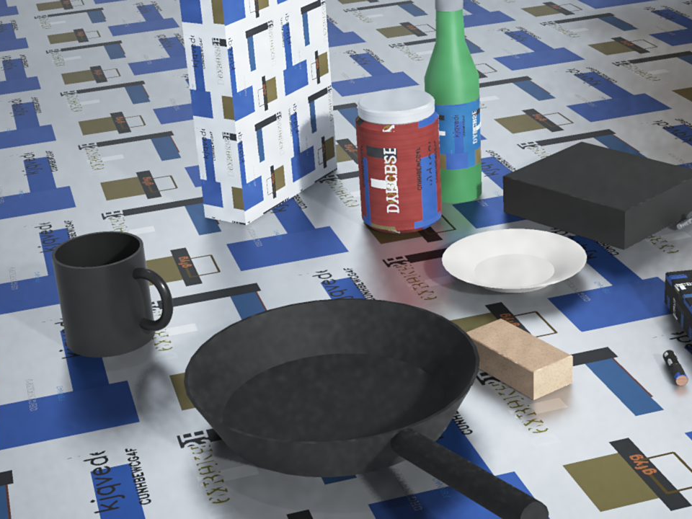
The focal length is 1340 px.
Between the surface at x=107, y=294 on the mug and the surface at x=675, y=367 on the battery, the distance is 20 inches.
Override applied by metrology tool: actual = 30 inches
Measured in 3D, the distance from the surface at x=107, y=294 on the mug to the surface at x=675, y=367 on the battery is 30 inches.
